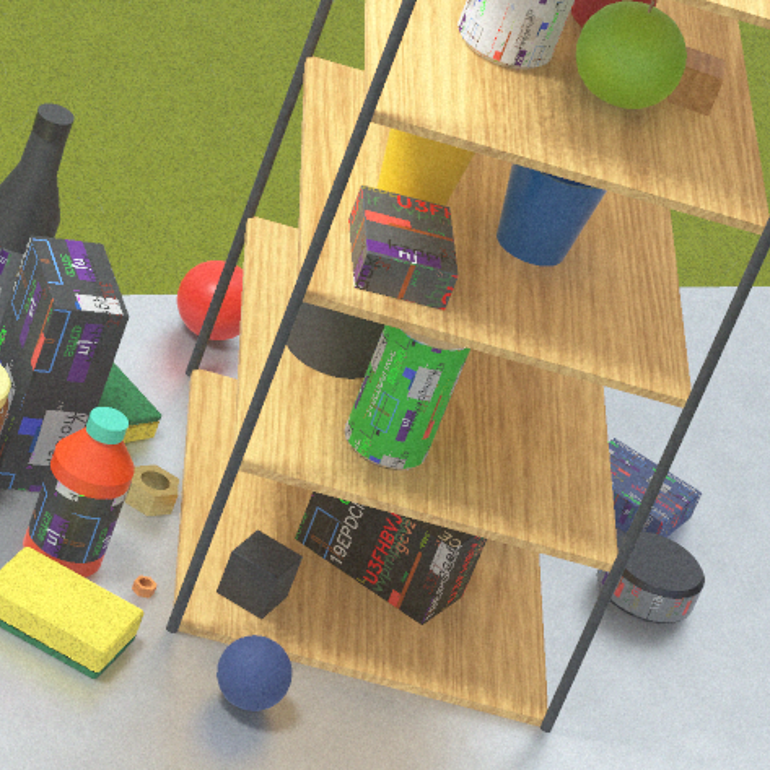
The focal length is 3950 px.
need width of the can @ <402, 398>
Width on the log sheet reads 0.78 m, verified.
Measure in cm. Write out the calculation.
0.78 m can't be right, so I'll go by the picture.
Depth ~ 297.4 cm
Edges: (362, 383), (442, 414)
Apparent size = sqrt((442 - 362)**2 + (414 - 383)**2) = 86 px
Real size = depth * apparent size / focal length = 297.4 * 86 / 3950 = 6.5 cm
